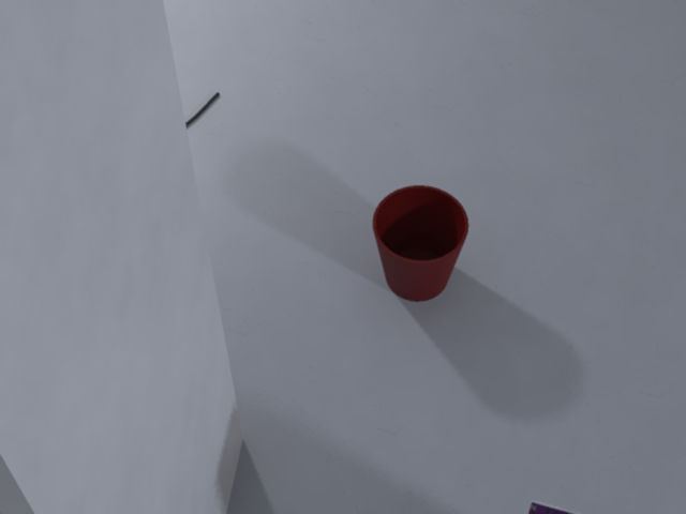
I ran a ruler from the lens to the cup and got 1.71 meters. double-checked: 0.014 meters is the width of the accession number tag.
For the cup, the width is 0.12 meters.
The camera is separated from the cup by 1.71 meters.
